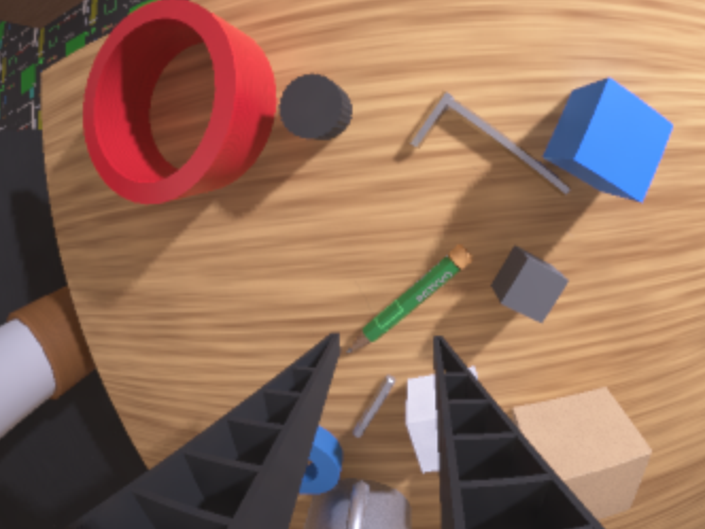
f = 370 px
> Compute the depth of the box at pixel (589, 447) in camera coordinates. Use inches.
6.2in
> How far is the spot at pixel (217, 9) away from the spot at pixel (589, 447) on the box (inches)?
12.5in
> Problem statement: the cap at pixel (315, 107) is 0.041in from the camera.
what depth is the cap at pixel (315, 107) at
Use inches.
About 5.9in, going by the photo. Is 0.041in a typo?
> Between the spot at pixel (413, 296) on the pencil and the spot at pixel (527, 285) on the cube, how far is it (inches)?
2.3in
